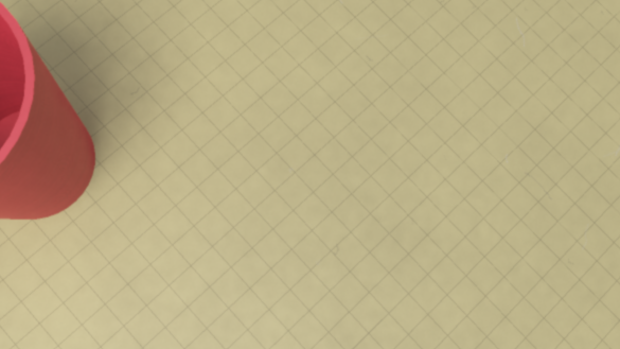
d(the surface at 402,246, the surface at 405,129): 6.5 cm
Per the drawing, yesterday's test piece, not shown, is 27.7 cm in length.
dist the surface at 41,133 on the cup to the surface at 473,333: 22.7 cm
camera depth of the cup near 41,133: 21.4 cm
